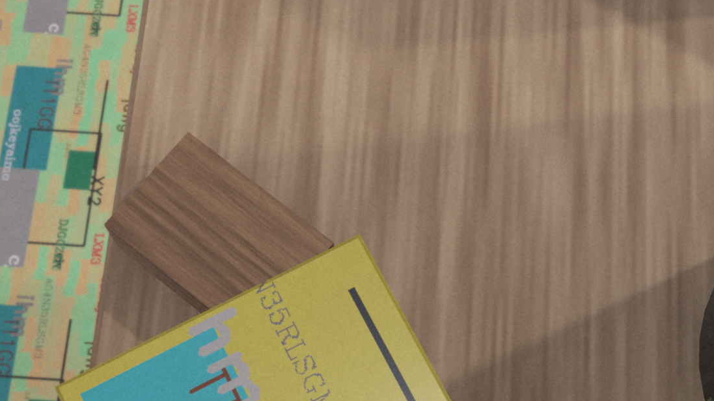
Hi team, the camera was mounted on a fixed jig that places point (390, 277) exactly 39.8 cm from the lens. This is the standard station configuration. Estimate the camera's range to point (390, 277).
39.8 cm

